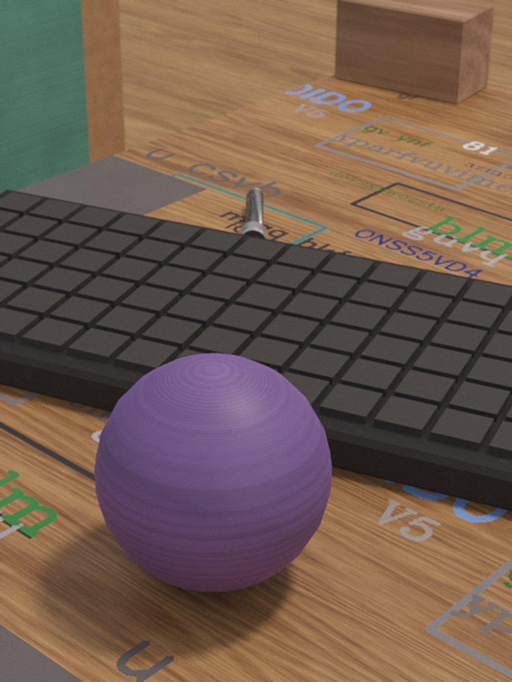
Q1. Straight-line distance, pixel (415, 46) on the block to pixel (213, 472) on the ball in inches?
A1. 18.1 inches

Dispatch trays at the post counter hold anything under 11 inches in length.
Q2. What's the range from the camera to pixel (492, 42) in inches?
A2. 125.9 inches

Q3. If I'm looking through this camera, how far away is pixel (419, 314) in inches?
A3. 20.8 inches

